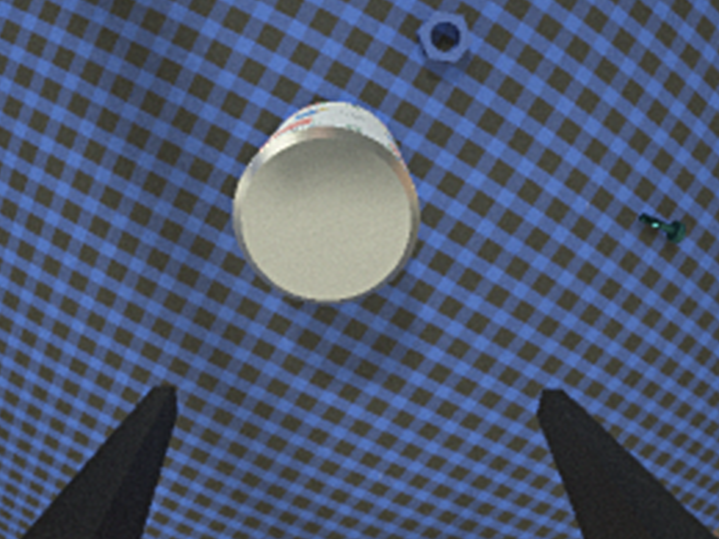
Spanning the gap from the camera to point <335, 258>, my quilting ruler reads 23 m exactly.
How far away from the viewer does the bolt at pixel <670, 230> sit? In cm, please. Roughly 33 centimetres.
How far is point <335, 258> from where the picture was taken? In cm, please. About 22.8 centimetres, going by the photo. Is 23 m a typo?
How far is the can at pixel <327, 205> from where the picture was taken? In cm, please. 22 centimetres.
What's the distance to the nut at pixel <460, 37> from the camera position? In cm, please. The depth is 28.7 centimetres.
